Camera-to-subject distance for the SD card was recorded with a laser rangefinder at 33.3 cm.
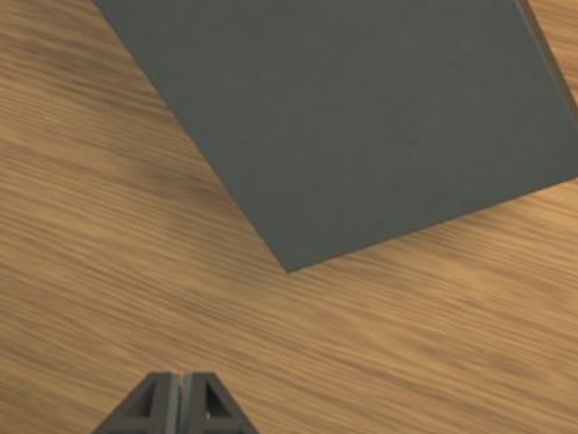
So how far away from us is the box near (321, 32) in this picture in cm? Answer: around 26.4 cm
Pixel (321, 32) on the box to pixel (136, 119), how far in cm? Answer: around 14.5 cm
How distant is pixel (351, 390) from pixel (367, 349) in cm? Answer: around 4.4 cm
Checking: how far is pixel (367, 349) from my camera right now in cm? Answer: around 41.9 cm
